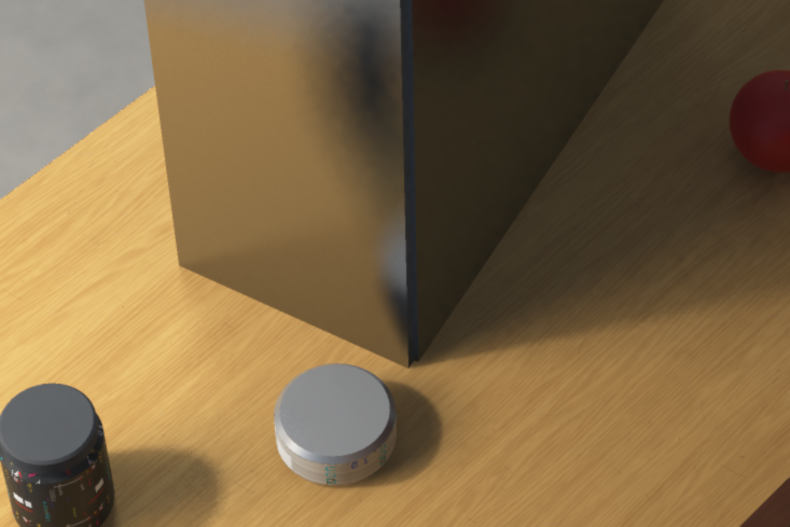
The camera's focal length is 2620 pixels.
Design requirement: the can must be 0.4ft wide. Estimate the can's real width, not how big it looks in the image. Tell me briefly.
It's about 0.3ft across.
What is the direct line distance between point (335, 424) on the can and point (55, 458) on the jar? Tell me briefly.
Just about 0.7ft.
